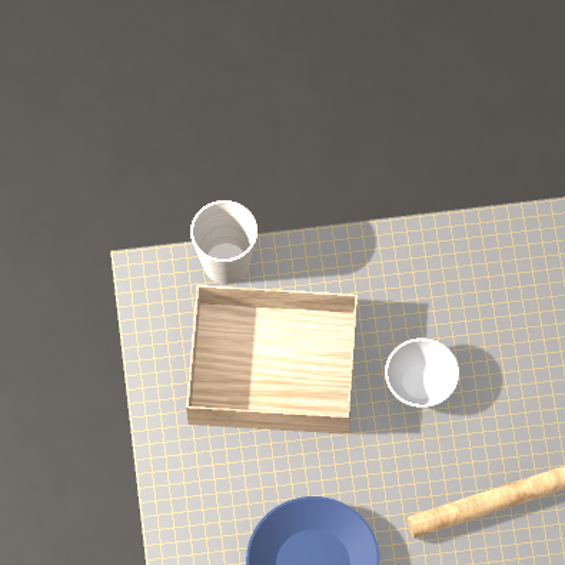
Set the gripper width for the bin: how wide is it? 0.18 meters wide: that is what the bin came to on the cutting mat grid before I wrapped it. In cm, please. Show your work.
Actual size = 18.0 cm, as given
Answer: 18.0 cm
